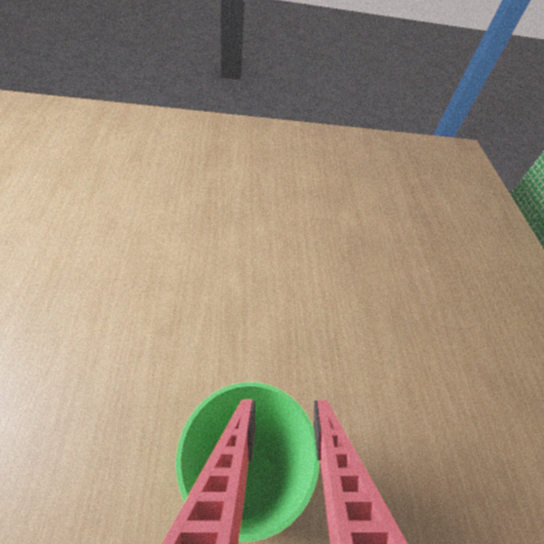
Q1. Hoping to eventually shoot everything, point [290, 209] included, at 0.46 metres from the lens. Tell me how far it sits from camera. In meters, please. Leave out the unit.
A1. 0.53

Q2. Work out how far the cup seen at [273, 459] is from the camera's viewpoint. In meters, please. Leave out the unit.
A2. 0.322

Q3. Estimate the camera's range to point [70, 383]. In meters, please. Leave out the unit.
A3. 0.357

